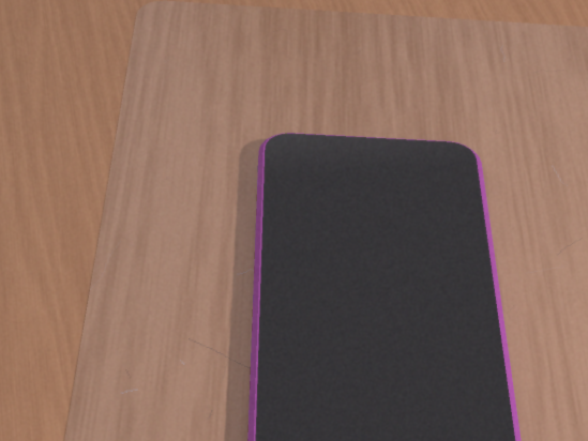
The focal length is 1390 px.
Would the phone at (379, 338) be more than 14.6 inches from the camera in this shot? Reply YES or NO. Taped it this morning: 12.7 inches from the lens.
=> NO
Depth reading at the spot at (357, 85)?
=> approximately 16 inches
